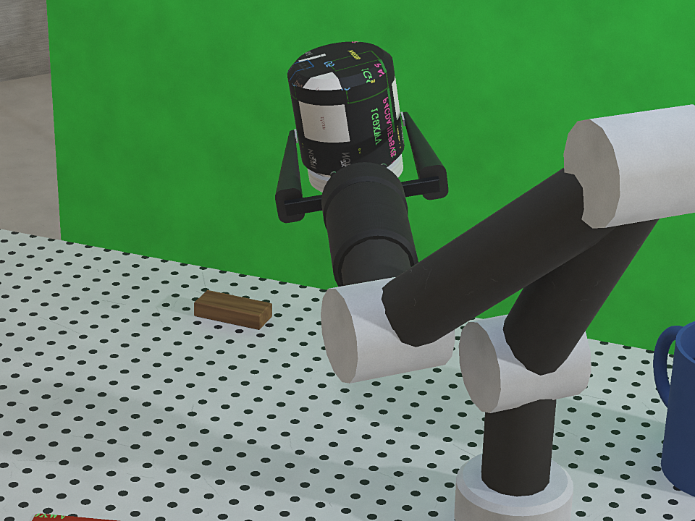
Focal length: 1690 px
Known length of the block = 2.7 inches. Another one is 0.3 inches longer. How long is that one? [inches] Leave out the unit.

3

